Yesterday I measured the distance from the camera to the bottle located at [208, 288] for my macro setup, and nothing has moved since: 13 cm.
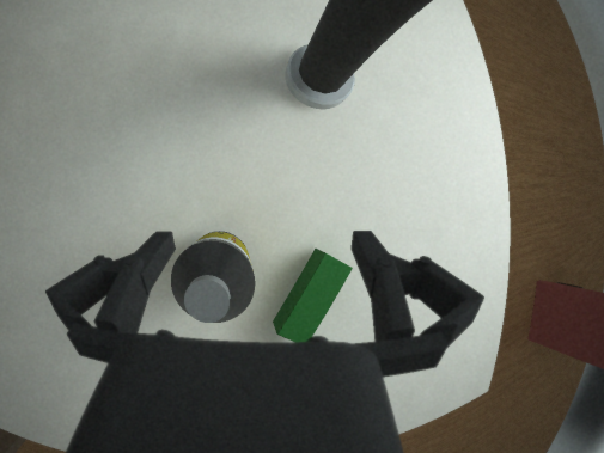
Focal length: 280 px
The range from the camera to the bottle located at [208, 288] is 13 cm.
